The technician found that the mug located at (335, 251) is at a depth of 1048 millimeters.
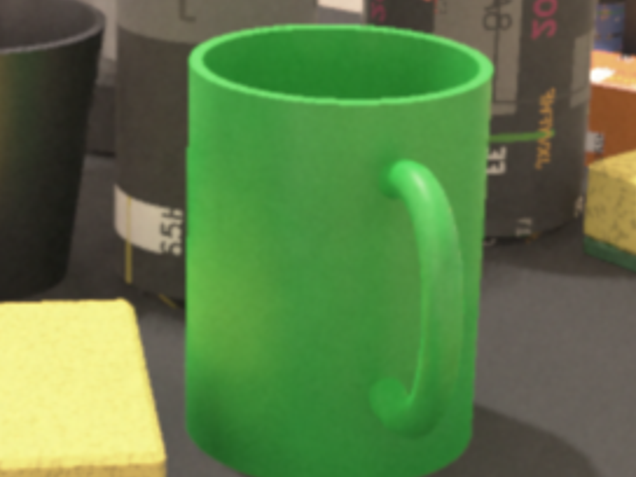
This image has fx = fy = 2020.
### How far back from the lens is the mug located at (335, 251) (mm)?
1048 millimeters

